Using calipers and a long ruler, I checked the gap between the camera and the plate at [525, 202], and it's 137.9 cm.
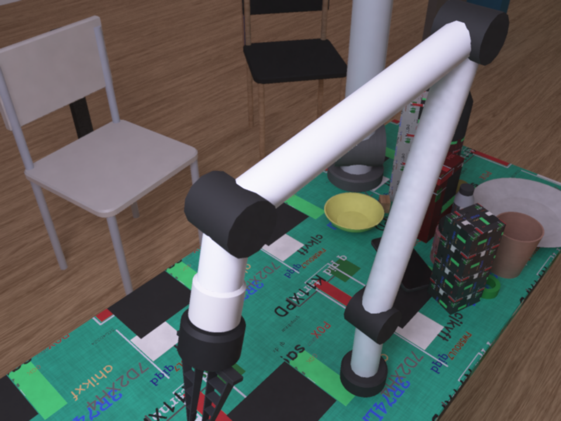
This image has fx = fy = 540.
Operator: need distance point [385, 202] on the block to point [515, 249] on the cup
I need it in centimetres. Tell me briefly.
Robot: Straight line: 33.3 cm.
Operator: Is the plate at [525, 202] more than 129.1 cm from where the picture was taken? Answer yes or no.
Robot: yes
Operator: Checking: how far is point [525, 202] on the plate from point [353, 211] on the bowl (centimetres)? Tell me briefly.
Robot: Straight line: 44.5 cm.
